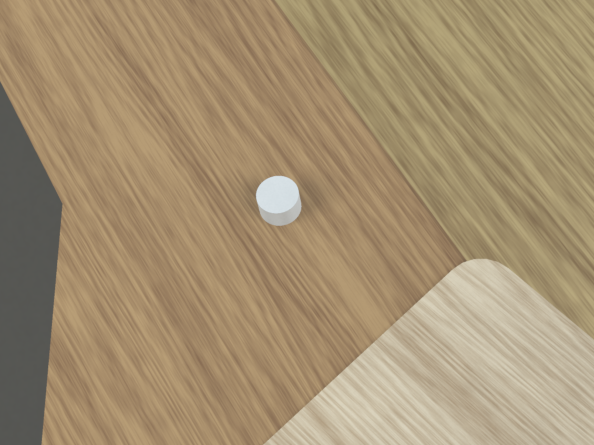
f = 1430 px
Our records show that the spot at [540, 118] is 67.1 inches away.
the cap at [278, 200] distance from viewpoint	26.8 inches
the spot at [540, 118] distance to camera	67.1 inches
